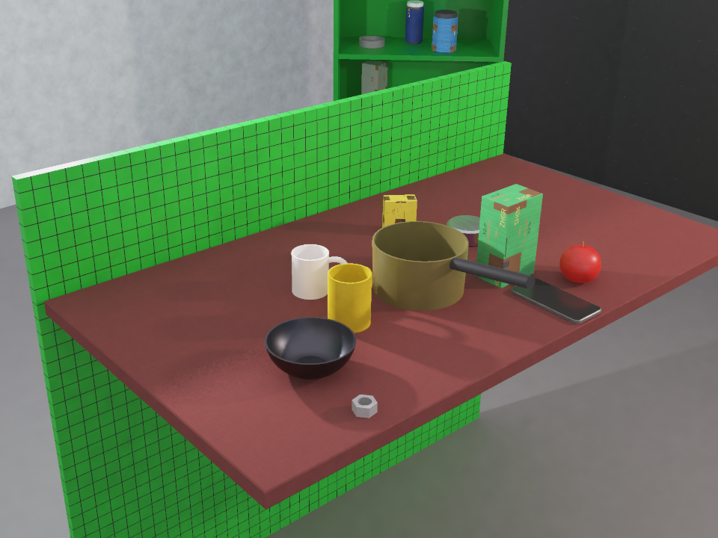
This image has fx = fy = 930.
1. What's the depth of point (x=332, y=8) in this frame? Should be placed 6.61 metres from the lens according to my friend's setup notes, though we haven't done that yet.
about 4.99 metres
